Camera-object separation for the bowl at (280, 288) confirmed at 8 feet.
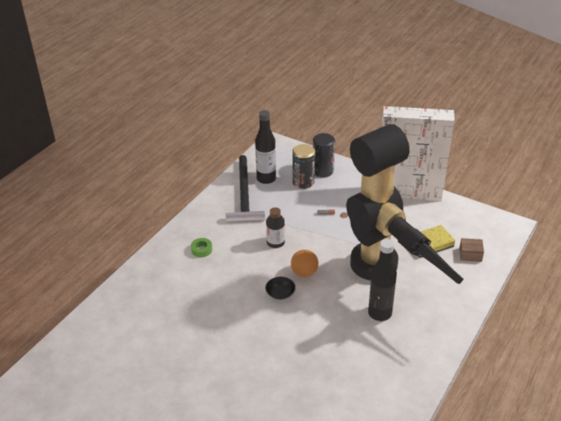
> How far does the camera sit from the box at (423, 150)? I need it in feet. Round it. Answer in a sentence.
The box at (423, 150) has a depth from the camera of 9 feet.
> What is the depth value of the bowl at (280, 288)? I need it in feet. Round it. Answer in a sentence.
The z-distance from the camera to the bowl at (280, 288) is 8 feet.
